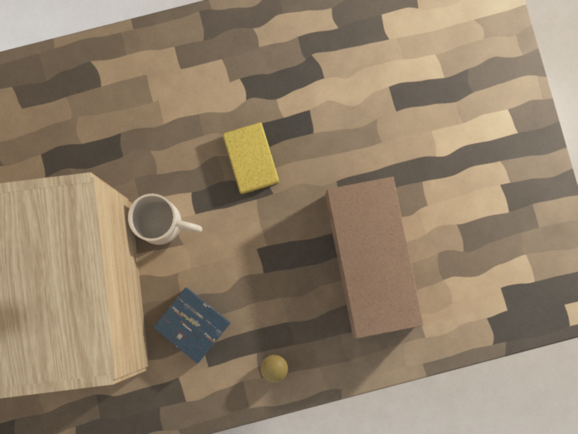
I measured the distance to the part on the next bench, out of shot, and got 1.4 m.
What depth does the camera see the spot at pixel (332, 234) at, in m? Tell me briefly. Depth: 1.6 m.
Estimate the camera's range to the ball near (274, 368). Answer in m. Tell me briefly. The camera is 1.5 m from the ball near (274, 368).
